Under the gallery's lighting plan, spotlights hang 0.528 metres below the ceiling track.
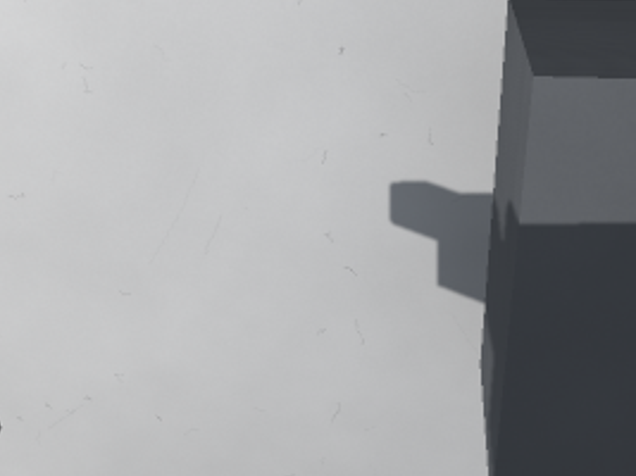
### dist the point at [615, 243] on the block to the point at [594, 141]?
Approx. 0.021 metres

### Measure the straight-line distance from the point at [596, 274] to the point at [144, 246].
Approx. 0.123 metres

